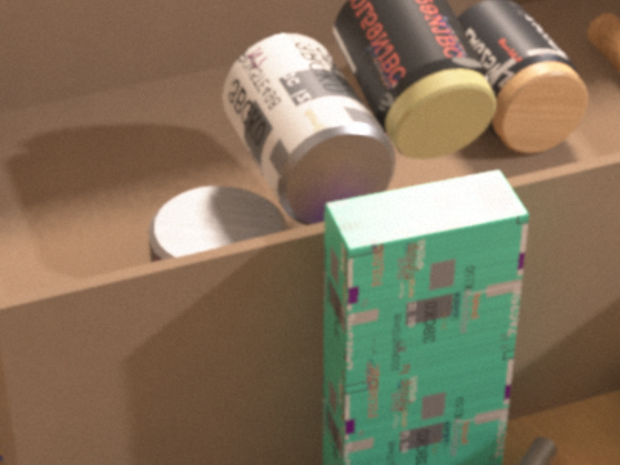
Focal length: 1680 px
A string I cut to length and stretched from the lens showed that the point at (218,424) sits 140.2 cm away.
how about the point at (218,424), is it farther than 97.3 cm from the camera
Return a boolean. true
